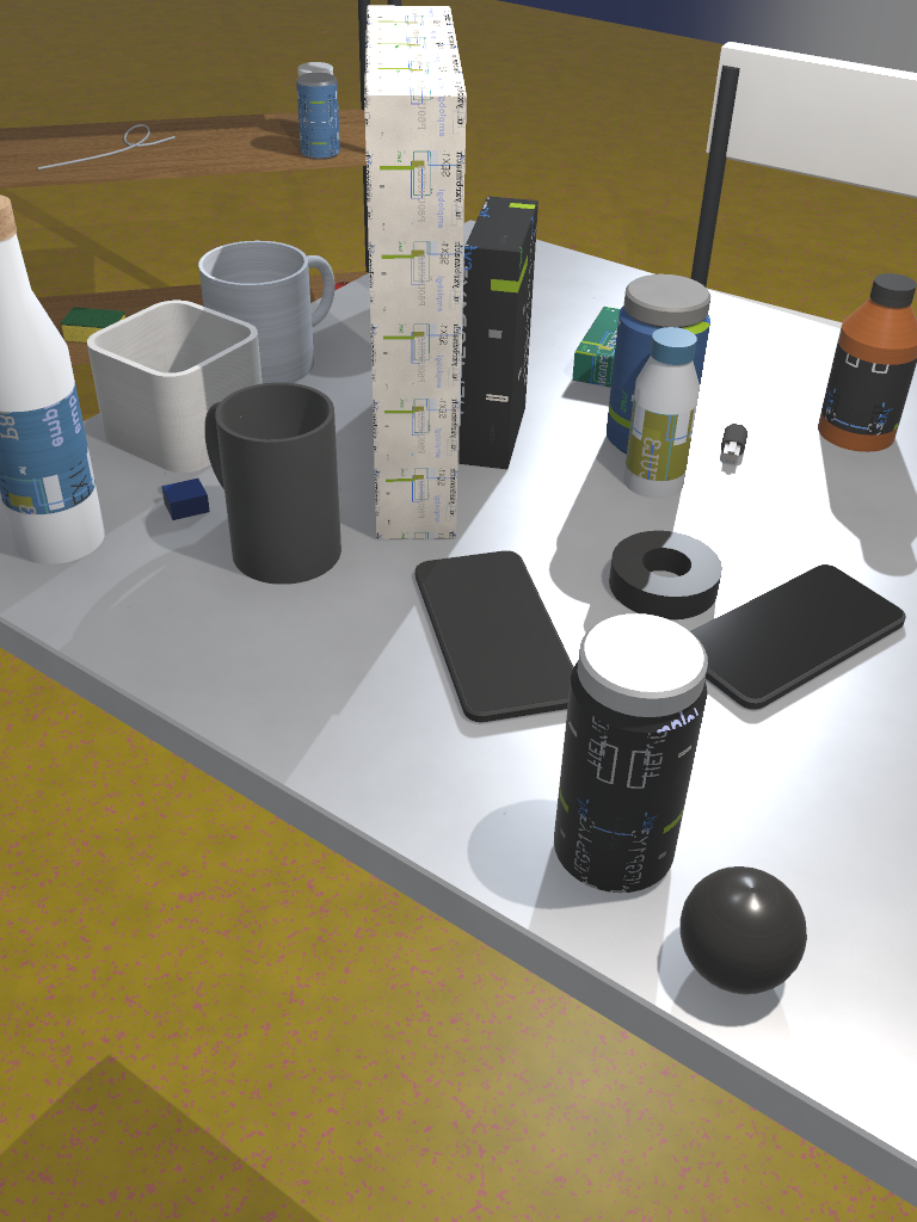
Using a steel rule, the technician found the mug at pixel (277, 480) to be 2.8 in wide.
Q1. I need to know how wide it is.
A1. 2.8 in

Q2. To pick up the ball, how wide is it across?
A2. approximately 2.2 in

